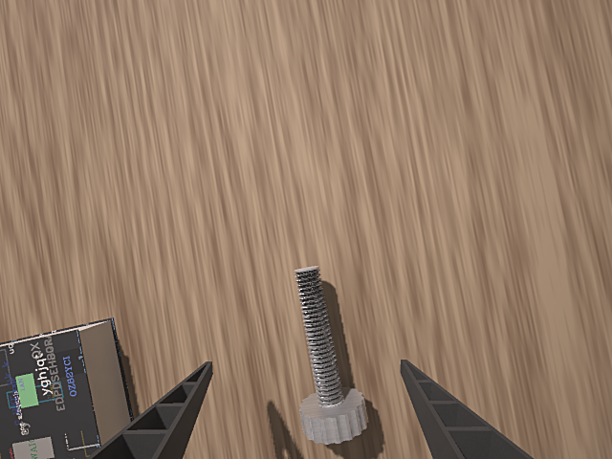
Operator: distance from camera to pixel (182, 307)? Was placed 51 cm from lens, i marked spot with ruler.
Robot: 51 cm.
